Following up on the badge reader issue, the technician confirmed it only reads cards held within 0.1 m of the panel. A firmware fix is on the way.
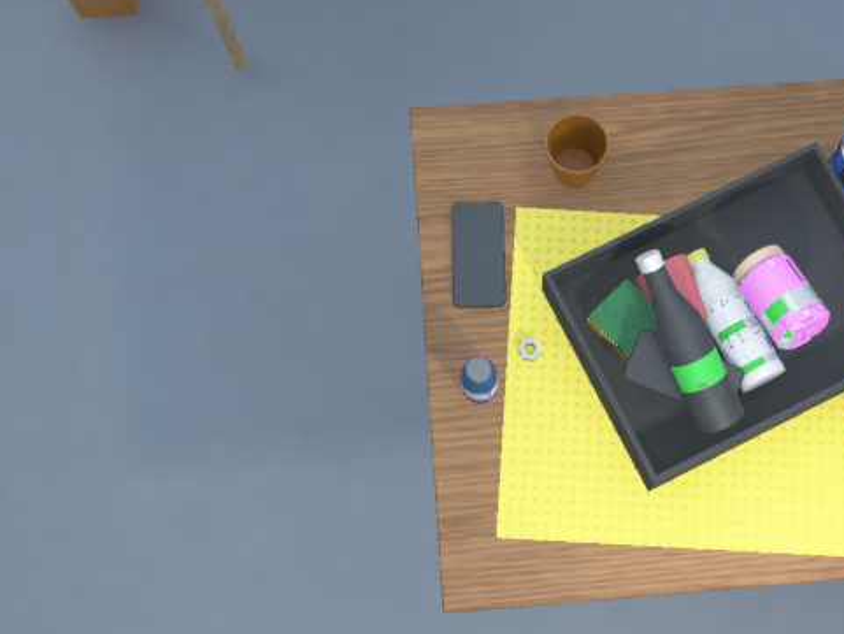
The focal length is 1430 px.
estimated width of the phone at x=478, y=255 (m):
0.07
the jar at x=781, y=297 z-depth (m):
1.75
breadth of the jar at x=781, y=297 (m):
0.07
